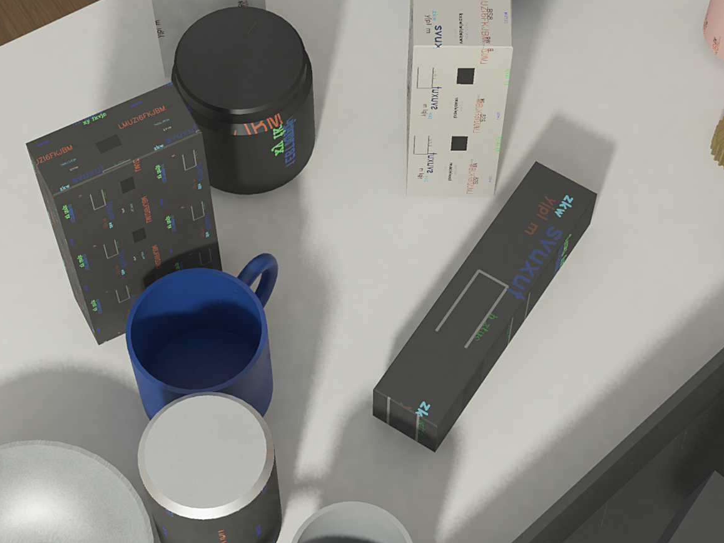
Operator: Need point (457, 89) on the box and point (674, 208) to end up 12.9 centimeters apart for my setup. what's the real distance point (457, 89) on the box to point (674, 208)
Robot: Estimated: 19.4 centimeters.
